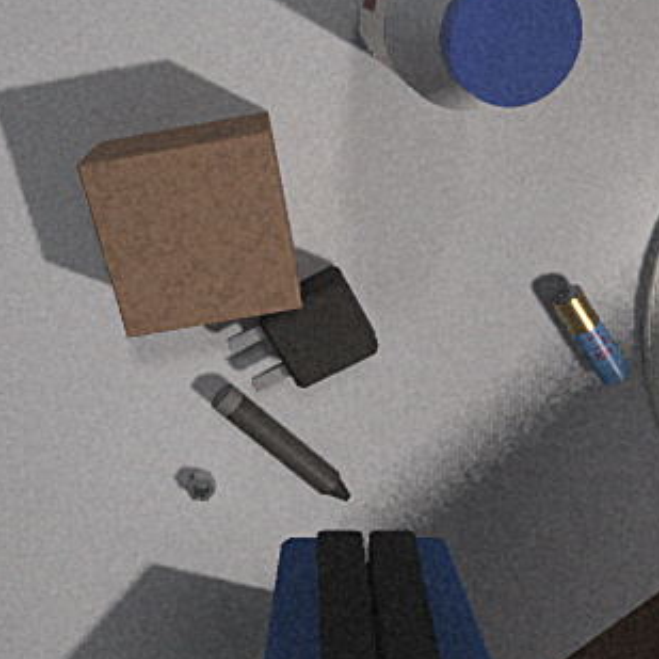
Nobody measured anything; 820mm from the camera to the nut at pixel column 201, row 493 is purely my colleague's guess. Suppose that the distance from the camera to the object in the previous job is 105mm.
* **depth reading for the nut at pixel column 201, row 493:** 395mm
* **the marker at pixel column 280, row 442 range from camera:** 375mm
